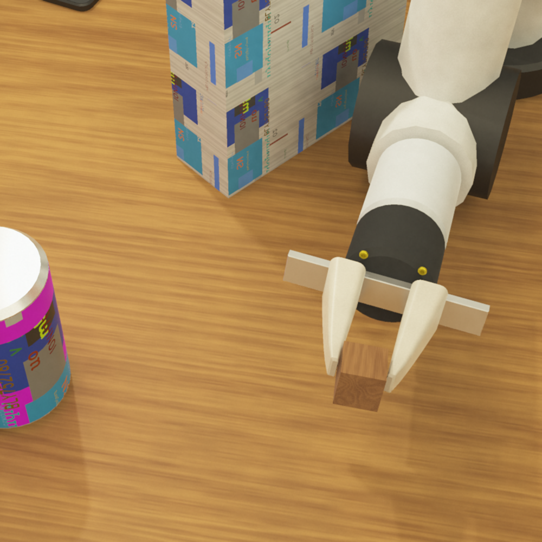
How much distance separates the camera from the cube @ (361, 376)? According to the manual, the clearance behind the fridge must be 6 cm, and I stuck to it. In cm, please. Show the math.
Physical size ~ 2.7 cm
Opposite edges: (336, 371), (386, 381)
Size in the image = sqrt((386 - 336)**2 + (381 - 371)**2) = 51 px
Focal length ~ 1140 px
Distance = focal length * physical size / size in the image = 1140 * 2.7 / 51 = 60.4 cm
